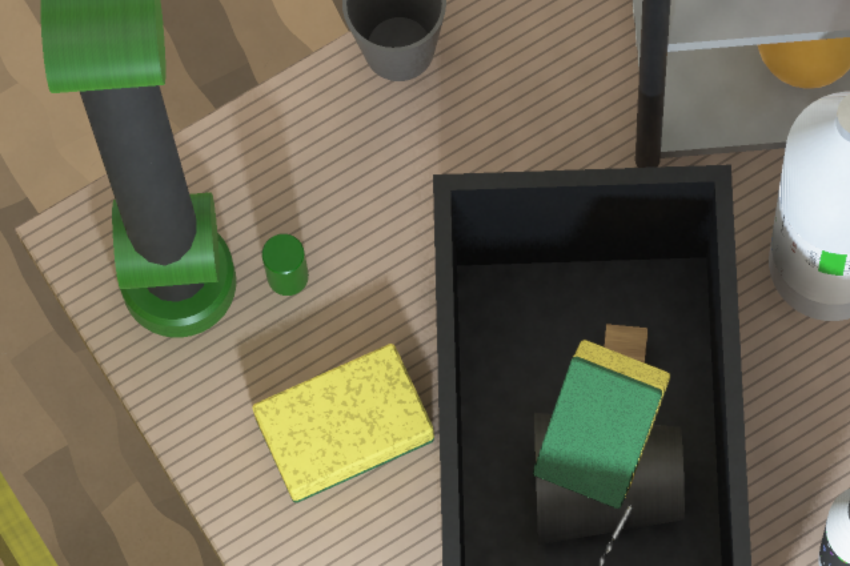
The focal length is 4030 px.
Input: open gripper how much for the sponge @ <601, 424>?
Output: 6 cm
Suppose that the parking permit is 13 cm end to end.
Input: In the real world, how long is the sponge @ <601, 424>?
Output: 10 cm
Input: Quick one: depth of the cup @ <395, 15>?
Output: 291 cm
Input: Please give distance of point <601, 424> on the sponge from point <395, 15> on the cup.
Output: 40 cm
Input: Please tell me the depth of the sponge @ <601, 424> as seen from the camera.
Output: 266 cm
